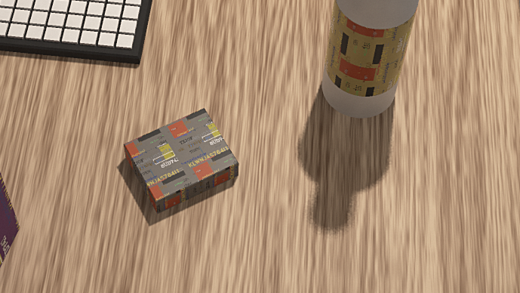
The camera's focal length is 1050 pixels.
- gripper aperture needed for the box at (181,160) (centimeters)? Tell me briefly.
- The physical width of the box at (181,160) comes out to 9.1 cm.
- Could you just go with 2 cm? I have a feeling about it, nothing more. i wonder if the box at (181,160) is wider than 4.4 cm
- Yes
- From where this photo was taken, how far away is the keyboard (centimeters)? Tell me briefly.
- The keyboard sits 111.7 cm from the camera.
